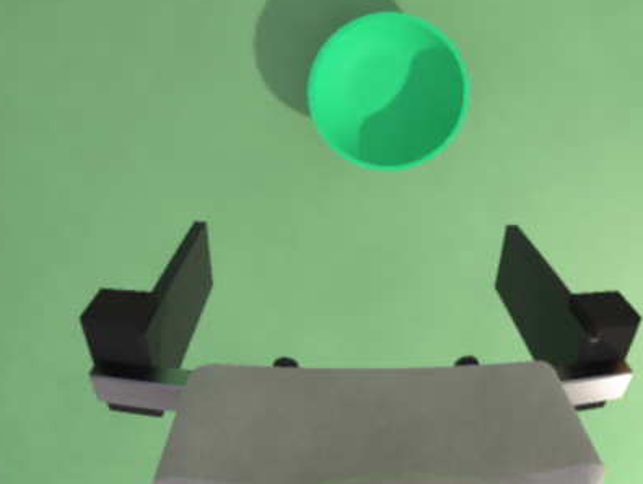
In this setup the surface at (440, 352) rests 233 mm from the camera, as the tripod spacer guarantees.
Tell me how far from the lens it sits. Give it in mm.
That's given as 233 mm.
